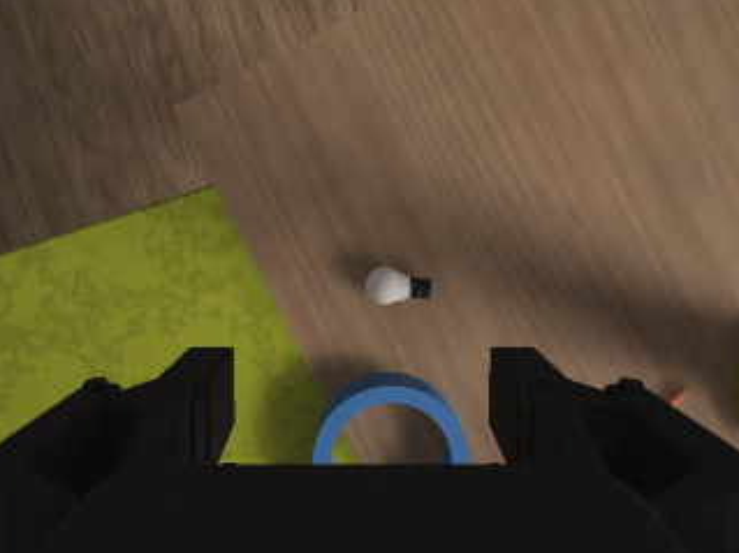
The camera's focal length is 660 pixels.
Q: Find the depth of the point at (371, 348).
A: 44.6 cm.
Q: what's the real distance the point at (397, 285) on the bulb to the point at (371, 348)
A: 5.3 cm.
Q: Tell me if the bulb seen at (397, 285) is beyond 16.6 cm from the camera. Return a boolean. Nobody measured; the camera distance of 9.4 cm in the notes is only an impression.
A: True.
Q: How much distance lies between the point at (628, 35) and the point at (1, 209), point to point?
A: 111.8 cm.
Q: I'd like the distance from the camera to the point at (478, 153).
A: 42.1 cm.
